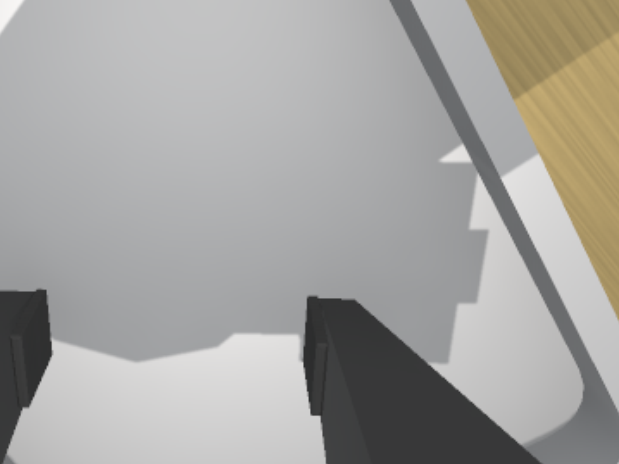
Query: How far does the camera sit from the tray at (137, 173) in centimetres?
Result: Roughly 12.7 centimetres.
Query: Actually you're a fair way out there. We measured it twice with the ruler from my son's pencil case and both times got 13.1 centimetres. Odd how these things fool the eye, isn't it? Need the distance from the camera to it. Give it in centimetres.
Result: I'll go with the given 13.1 centimetres.
